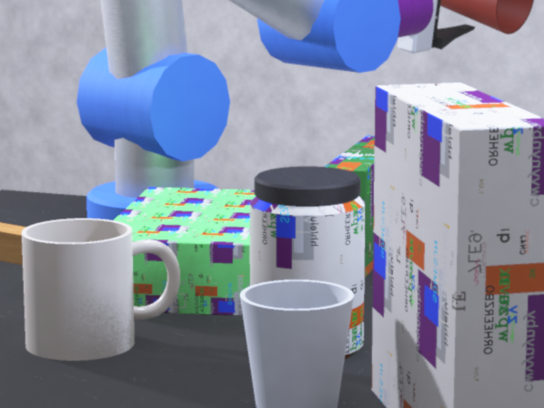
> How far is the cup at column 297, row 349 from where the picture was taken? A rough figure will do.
about 105 cm
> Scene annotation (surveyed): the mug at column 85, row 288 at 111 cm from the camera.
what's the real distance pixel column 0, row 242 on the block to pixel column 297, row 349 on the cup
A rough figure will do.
about 48 cm
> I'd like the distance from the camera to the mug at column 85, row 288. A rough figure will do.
111 cm
